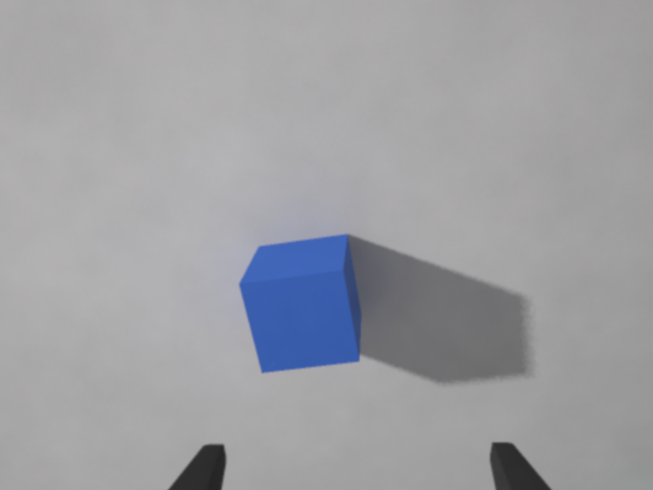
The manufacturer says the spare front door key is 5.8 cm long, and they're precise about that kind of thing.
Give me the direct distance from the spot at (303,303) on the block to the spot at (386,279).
5.1 cm or so.
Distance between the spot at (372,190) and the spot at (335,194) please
Approximately 1.6 cm.
